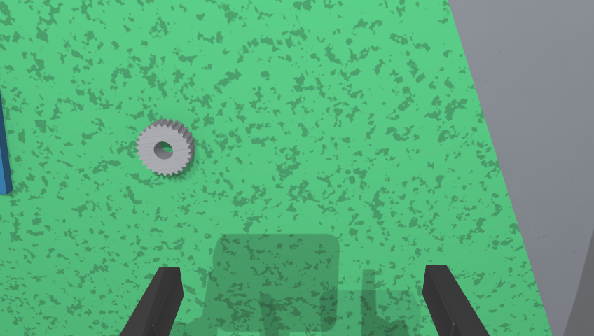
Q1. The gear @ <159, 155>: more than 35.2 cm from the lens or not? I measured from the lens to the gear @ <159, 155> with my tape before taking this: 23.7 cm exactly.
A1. no

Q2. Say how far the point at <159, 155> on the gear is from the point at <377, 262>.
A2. It comes to 15.4 cm.

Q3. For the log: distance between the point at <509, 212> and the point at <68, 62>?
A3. Straight line: 27.3 cm.

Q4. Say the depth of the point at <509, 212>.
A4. The depth is 26.1 cm.

